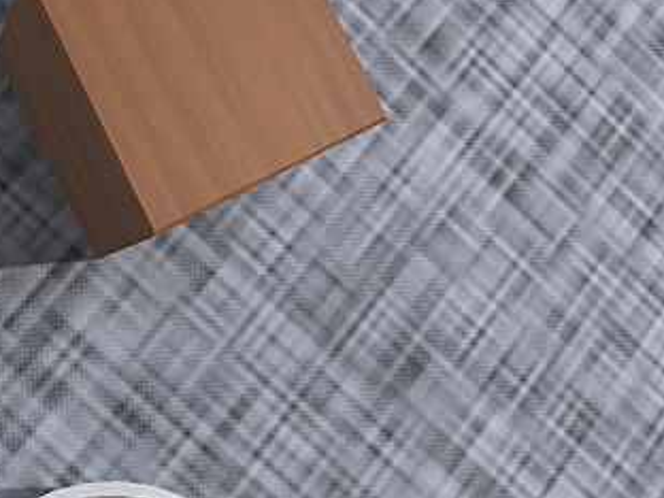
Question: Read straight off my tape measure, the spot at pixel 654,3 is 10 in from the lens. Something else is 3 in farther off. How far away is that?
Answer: Going by the figure you gave, it's 13 in.

